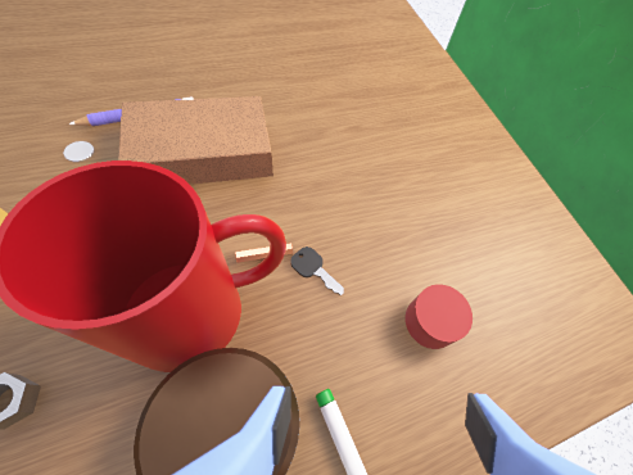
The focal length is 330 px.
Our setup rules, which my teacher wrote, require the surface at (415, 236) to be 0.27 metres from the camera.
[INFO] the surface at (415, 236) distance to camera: 0.285 metres
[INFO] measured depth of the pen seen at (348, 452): 0.194 metres
